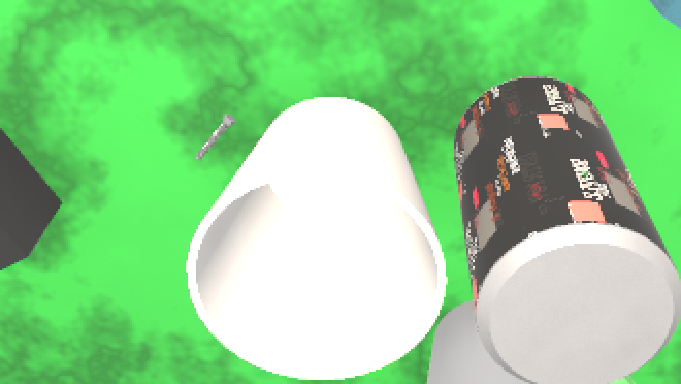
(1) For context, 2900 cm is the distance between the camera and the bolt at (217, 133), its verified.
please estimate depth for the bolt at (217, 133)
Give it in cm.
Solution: I think there's been a mix-up: it looks like 38.1 cm, not 2900 cm.
